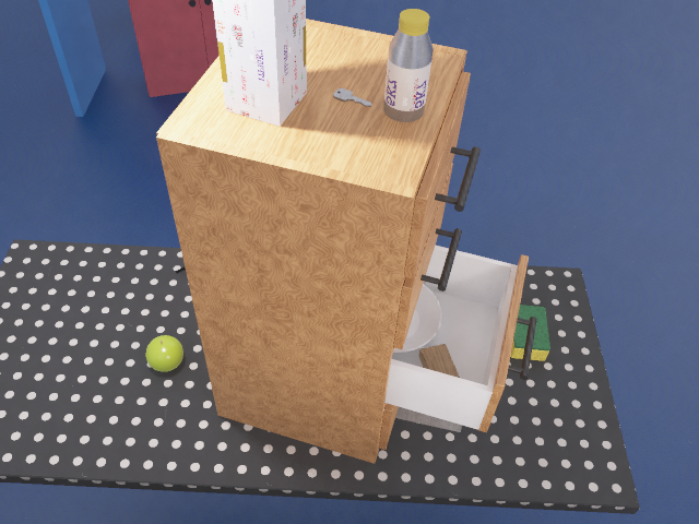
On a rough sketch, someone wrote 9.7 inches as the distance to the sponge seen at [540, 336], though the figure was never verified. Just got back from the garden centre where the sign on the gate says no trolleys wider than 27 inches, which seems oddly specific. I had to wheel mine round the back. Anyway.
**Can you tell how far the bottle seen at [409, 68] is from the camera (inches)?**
27.8 inches.

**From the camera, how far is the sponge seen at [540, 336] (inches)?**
49.5 inches.

